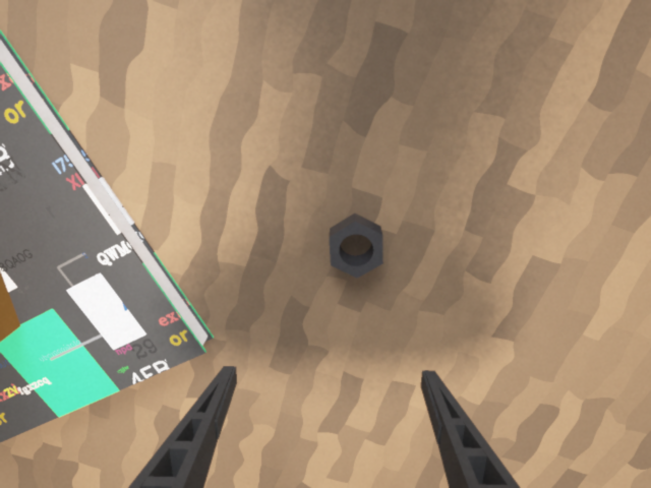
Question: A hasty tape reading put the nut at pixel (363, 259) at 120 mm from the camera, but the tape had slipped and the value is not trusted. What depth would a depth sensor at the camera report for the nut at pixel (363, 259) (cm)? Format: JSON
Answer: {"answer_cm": 16.5}

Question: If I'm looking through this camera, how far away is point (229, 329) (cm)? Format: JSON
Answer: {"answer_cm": 18.6}

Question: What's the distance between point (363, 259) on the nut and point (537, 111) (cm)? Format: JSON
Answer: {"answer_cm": 7.8}

